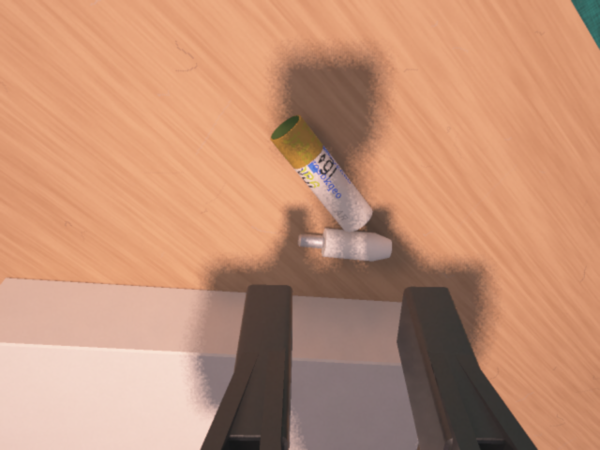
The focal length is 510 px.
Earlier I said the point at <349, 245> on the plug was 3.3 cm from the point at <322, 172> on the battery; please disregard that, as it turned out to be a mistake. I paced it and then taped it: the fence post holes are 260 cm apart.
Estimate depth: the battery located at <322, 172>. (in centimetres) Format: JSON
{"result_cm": 19.2}
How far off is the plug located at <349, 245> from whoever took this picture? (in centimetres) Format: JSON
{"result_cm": 21.3}
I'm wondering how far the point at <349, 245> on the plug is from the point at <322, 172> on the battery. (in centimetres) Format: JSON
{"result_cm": 3.7}
